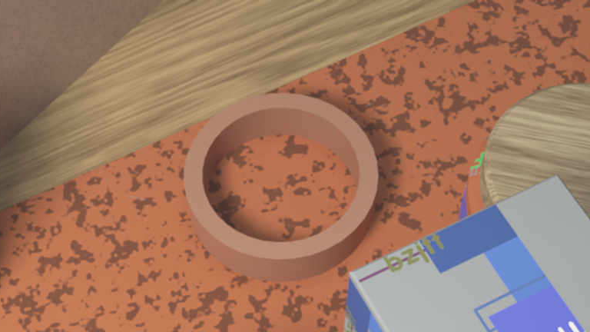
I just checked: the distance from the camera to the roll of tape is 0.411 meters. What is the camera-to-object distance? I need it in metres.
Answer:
0.411 meters
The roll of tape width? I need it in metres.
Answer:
approximately 0.067 meters
